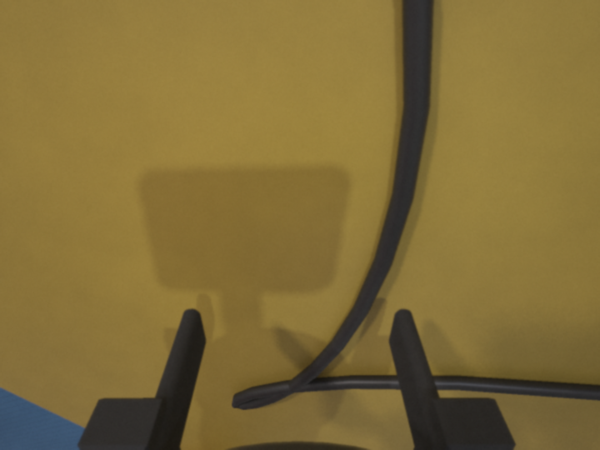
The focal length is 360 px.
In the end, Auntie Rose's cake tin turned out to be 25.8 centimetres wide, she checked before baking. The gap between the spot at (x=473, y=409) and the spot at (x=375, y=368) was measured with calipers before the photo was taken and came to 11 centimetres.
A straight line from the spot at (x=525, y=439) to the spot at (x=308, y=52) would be 27.2 centimetres long.
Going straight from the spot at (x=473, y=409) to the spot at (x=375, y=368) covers 11 centimetres.
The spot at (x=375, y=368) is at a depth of 20.1 centimetres.
